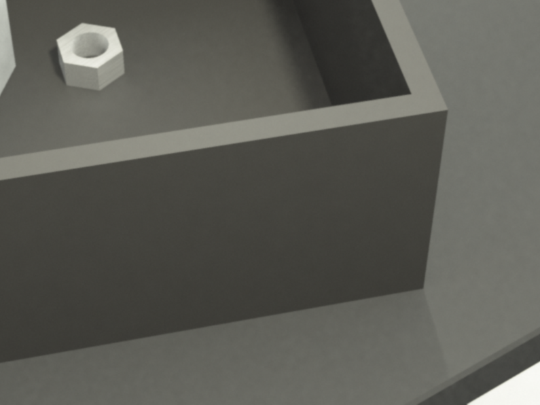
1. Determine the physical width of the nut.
3.4 cm
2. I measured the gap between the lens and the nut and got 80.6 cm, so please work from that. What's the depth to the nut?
80.6 cm
